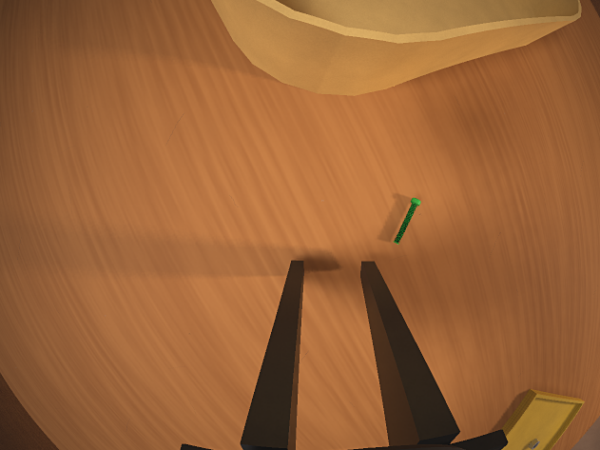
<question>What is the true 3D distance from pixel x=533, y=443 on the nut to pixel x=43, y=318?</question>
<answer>Somewhere around 23 inches.</answer>
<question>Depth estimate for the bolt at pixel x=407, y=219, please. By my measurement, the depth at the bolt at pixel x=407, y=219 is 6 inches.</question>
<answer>From what you told me, 6 inches.</answer>
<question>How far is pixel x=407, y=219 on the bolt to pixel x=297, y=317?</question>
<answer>I get 4 inches.</answer>
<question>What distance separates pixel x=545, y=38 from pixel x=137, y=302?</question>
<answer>16 inches</answer>
